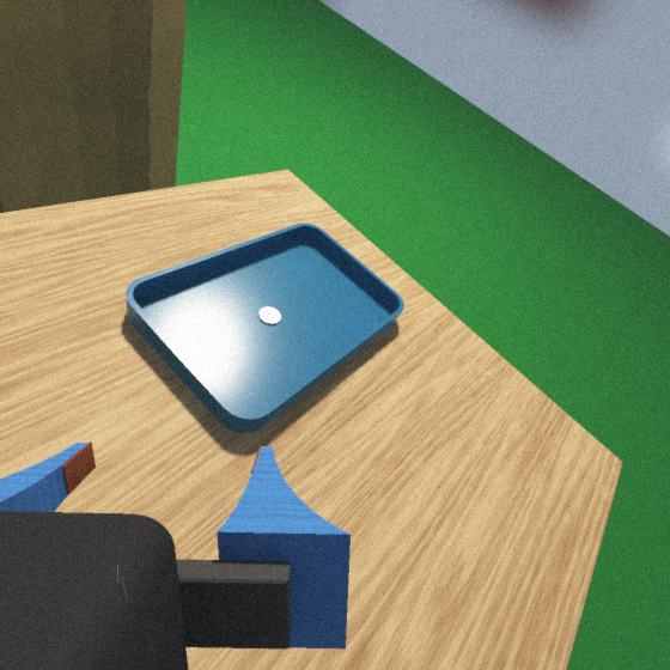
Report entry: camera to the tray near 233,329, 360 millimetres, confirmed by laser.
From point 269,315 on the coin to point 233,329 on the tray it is 40 millimetres.
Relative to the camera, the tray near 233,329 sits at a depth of 360 millimetres.
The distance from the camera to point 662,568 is 1181 millimetres.
